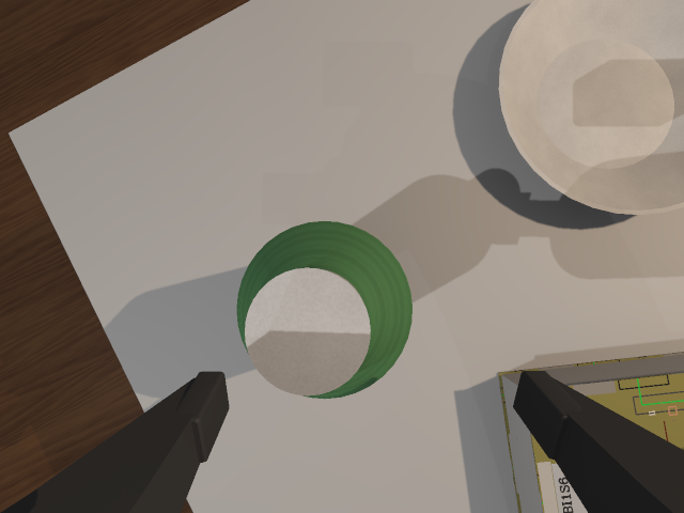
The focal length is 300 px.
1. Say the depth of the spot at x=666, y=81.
217 mm
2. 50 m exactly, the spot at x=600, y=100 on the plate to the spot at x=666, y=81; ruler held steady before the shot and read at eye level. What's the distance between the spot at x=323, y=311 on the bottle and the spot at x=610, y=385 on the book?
209 mm
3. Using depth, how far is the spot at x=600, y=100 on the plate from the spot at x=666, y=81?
About 50 mm, going by the photo. Is 50 m a typo?
